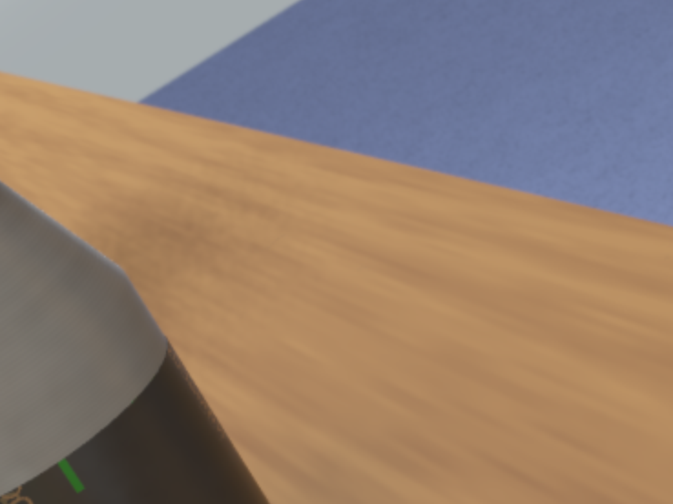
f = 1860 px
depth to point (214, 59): 483.5 cm
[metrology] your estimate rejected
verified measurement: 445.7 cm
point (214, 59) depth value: 445.7 cm
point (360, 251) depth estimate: 42.6 cm
